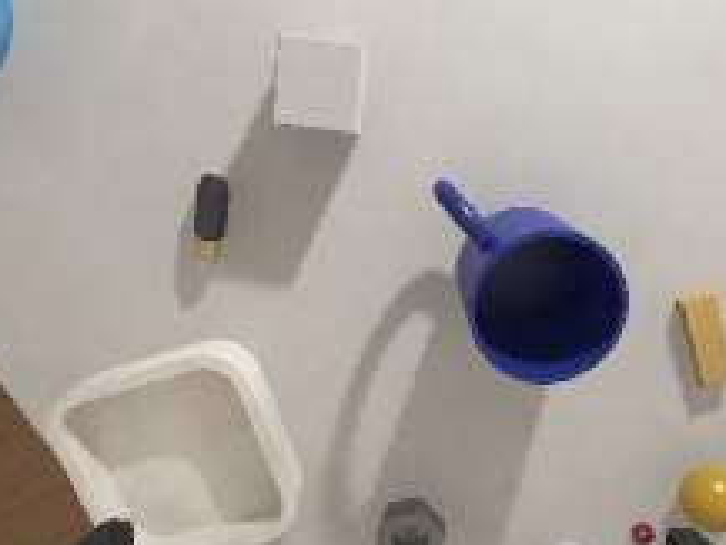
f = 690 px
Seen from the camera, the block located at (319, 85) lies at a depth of 34.5cm.
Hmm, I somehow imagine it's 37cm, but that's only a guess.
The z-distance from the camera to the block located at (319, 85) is 34.5cm.
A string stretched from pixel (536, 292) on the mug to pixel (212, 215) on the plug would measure 18.4cm.
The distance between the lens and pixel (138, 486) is 43.5cm.
